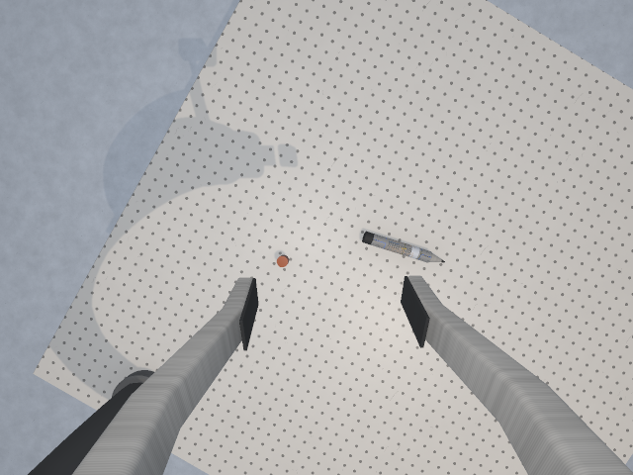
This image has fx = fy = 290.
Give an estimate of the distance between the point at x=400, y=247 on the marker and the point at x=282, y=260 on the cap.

About 18.3 cm.

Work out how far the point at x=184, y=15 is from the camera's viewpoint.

About 124.7 cm.

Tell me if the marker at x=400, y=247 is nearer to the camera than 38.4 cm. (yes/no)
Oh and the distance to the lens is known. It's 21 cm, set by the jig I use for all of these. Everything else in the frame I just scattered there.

Yes.

